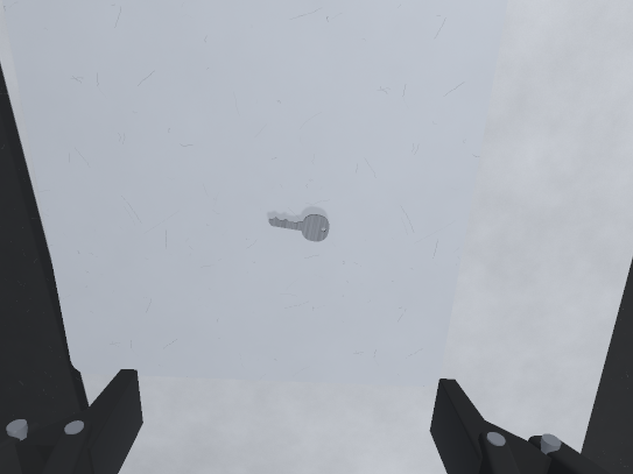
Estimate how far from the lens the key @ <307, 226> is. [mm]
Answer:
Approximately 353 millimetres.
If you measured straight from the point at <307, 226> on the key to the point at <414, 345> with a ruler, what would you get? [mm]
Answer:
Straight line: 157 millimetres.
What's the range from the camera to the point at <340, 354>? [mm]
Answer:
About 395 millimetres.
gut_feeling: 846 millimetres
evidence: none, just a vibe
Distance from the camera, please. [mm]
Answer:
Its depth is about 395 millimetres.
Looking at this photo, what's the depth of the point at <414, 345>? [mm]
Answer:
Its depth is about 394 millimetres.
